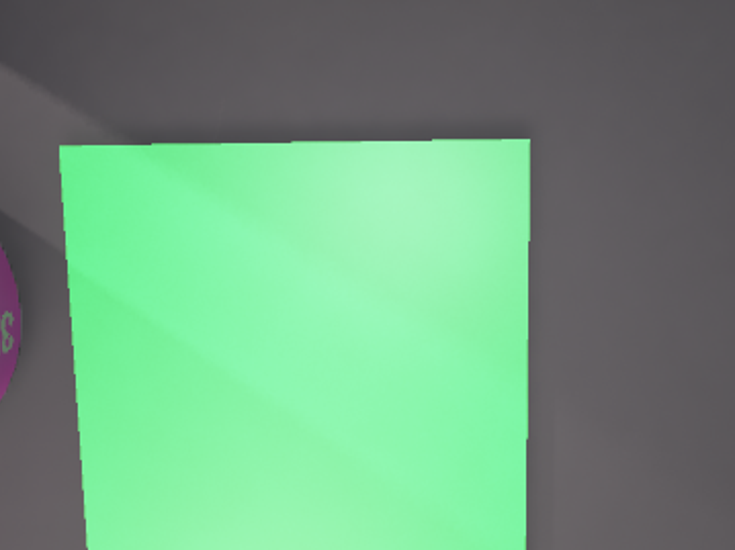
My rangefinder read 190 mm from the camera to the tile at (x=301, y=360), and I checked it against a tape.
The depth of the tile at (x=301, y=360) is 190 mm.
